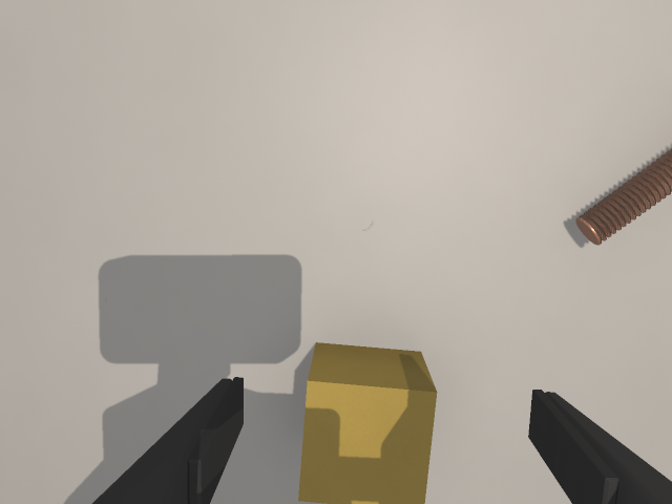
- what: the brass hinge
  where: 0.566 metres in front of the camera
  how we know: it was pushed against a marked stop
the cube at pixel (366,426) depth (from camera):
0.225 metres.
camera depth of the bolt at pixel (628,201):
0.241 metres.
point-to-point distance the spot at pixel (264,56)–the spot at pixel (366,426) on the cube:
0.171 metres.
